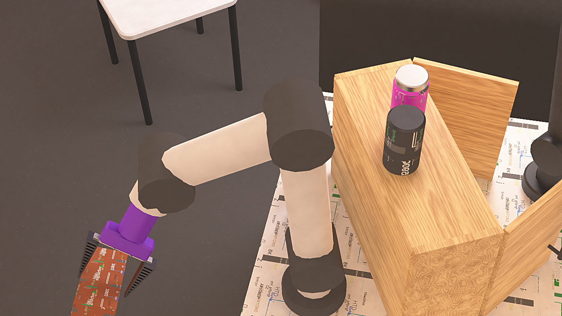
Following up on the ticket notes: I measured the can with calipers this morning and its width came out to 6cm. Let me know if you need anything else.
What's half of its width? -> That comes to 3cm.
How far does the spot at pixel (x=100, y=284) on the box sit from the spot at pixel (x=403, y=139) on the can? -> Straight line: 57cm.
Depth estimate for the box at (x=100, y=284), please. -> The camera is 141cm from the box at (x=100, y=284).
